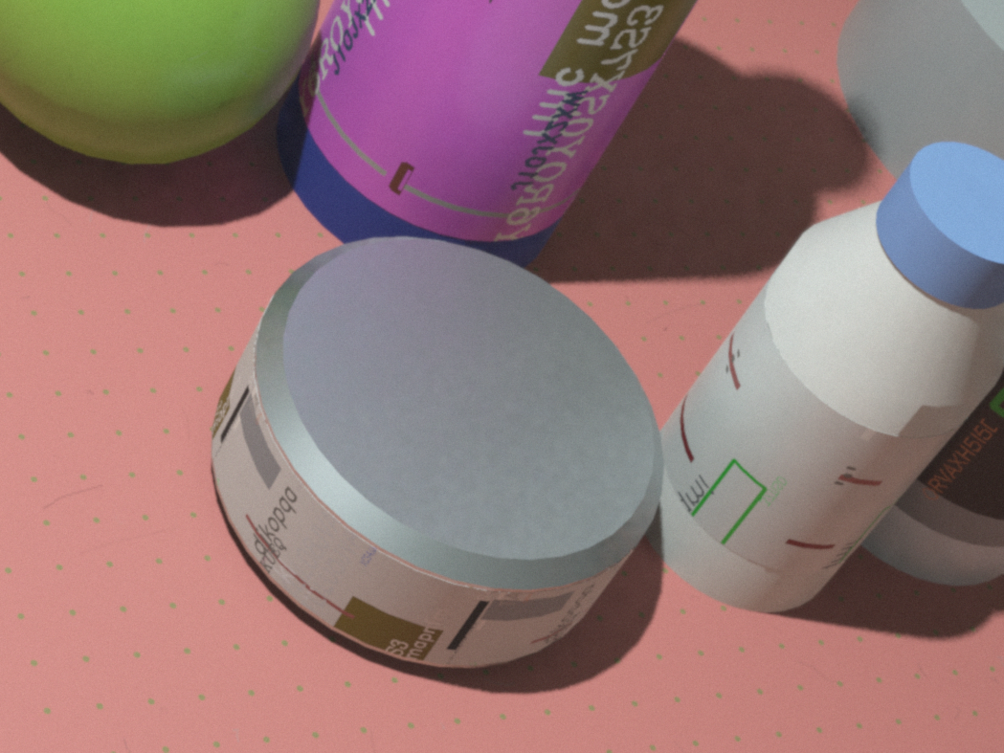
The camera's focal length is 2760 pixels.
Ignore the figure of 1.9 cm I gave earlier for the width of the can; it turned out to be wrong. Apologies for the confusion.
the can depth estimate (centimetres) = 51.6
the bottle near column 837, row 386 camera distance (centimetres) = 52.1
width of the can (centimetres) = 8.3
